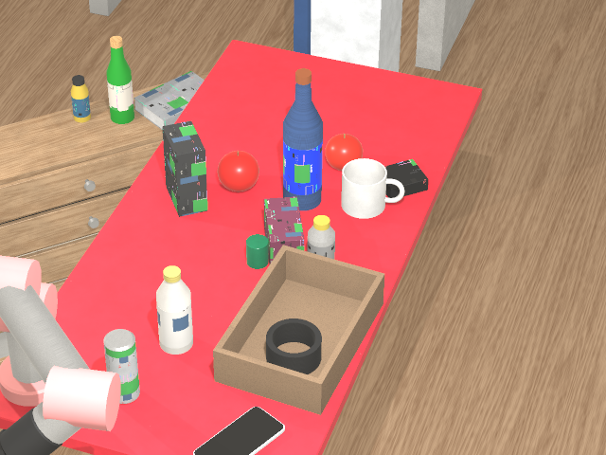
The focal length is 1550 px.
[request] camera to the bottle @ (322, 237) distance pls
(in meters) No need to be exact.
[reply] Looks like 2.8 m.
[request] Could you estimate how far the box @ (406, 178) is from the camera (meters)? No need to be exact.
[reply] About 3.1 m.
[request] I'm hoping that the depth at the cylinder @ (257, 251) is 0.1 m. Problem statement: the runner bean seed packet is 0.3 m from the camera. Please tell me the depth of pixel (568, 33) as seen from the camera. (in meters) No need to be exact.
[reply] Its depth is about 5.2 m.
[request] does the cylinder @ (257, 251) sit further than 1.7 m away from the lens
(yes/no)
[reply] yes
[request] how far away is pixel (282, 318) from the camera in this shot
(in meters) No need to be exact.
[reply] The depth is 2.8 m.
